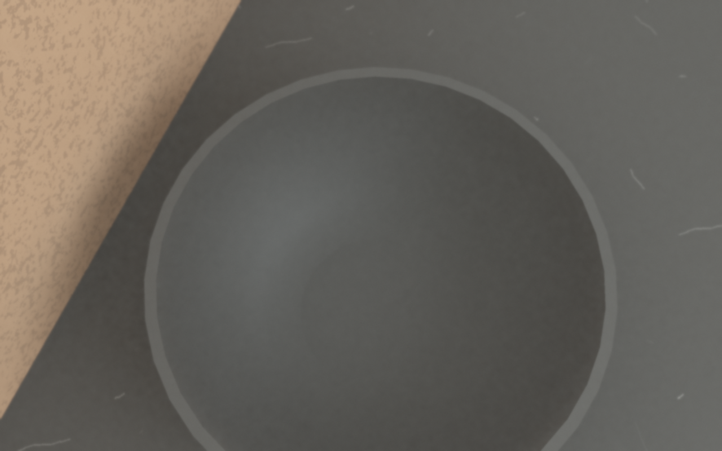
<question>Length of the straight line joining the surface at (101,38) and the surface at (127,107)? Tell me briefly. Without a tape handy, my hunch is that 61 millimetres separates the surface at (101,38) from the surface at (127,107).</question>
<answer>Estimated: 32 millimetres.</answer>
